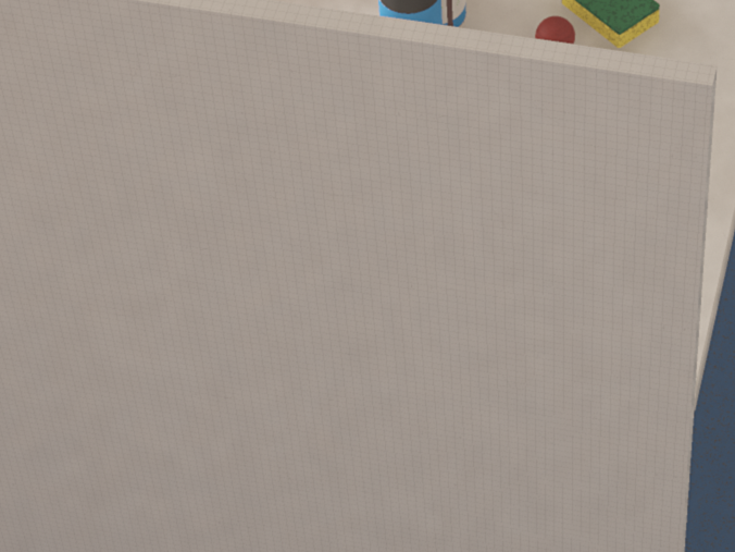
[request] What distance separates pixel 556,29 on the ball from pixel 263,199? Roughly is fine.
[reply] Approximately 57 cm.
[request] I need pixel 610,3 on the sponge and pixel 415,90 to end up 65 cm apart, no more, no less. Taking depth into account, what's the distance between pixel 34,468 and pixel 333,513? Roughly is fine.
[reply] Approximately 30 cm.
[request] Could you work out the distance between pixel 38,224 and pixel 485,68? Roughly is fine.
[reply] Approximately 47 cm.
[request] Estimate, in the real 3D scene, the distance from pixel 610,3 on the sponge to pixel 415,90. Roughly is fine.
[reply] Approximately 70 cm.
